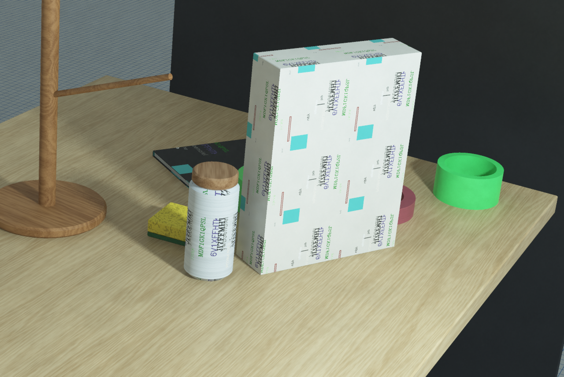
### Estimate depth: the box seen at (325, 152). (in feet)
5.2ft

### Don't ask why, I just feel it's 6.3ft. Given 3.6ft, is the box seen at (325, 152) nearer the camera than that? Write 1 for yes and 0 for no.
0

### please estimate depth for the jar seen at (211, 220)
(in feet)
5ft

